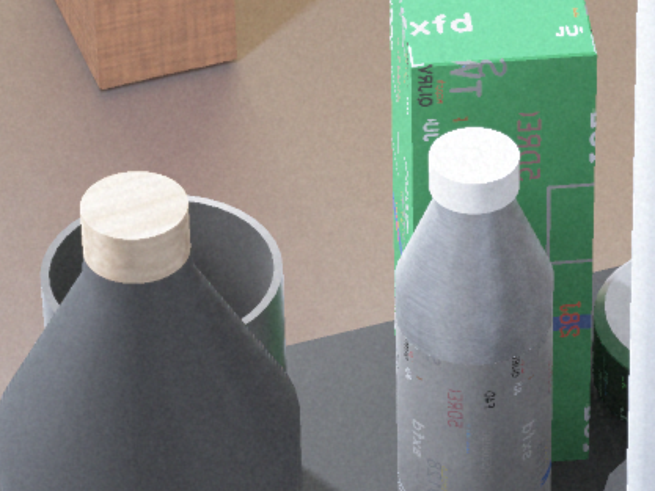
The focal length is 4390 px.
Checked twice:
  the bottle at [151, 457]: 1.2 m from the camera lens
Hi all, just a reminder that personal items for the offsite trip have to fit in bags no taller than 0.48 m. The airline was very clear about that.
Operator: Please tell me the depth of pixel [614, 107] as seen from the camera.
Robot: Roughly 3.13 m
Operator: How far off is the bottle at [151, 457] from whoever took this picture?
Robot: 1.2 m
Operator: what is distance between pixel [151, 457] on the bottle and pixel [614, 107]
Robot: Roughly 1.96 m
